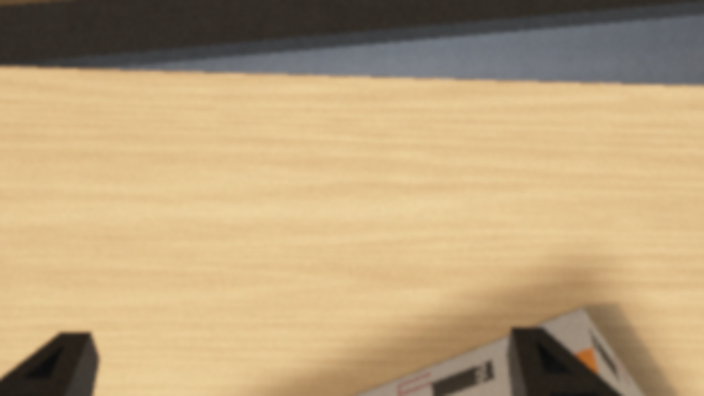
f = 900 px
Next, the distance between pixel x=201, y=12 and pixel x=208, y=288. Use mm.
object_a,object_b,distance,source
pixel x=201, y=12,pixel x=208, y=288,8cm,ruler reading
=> The stated value is 80 mm.
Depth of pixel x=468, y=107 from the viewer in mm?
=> 213 mm from the camera.
